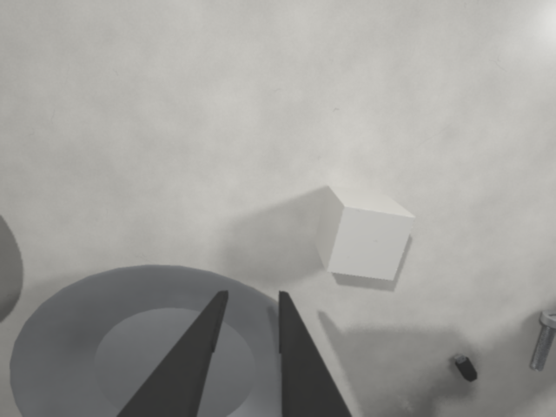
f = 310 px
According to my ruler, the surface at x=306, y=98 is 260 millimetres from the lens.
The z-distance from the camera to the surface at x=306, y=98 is 260 millimetres.
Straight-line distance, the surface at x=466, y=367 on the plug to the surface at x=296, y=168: 316 millimetres.
